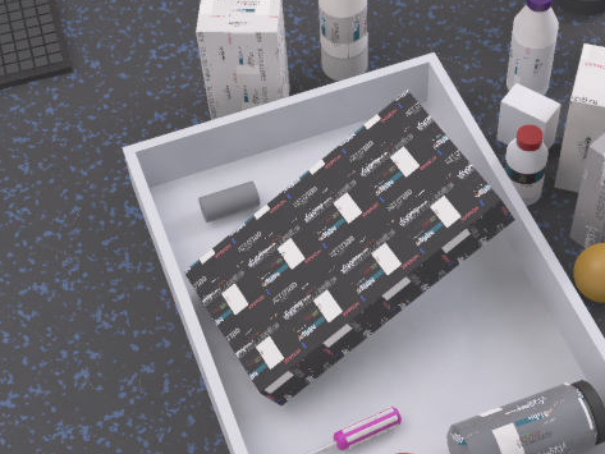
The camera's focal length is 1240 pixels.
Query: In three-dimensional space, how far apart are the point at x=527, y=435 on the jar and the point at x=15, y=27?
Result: 2.9 feet
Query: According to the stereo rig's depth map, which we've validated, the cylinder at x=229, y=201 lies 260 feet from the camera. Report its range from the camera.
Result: I think there's been a mix-up: it looks like 4.8 feet, not 260 feet.
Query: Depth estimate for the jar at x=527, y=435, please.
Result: 4 feet
